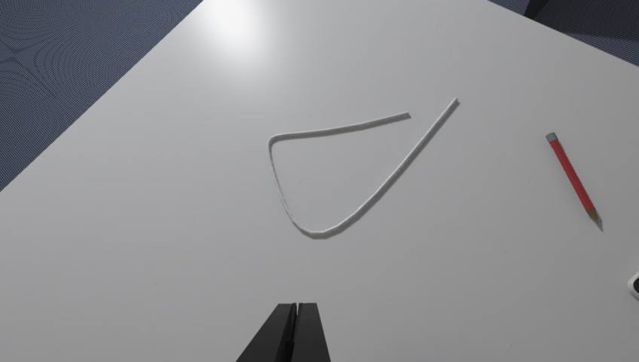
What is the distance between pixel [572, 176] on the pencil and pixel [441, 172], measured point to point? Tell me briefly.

Around 14.1 cm.

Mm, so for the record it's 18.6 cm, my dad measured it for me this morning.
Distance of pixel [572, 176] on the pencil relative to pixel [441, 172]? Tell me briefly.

18.6 cm, going by the figure you gave.

